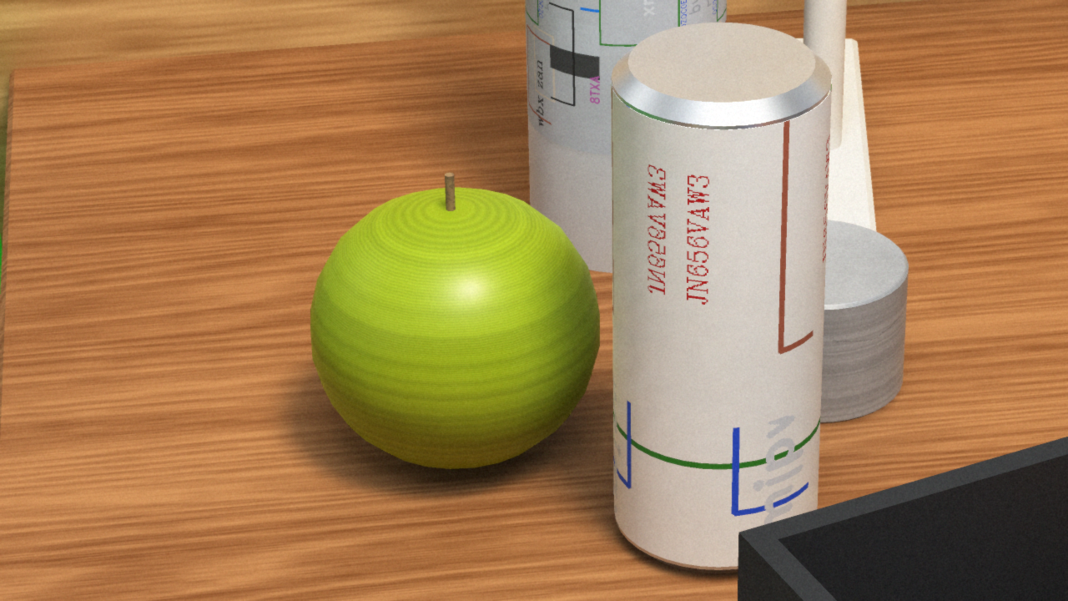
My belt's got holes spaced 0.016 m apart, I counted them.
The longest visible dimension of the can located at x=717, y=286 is 0.14 m.
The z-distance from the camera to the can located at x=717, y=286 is 0.705 m.
